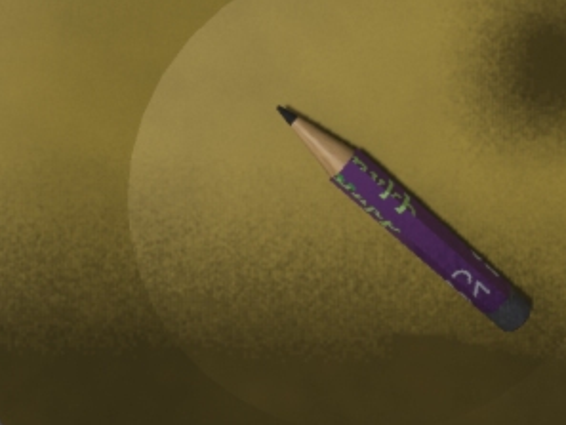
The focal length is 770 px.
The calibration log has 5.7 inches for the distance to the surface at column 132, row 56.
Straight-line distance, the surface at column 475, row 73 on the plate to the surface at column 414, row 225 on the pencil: 1.2 inches.
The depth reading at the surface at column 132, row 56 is 5.7 inches.
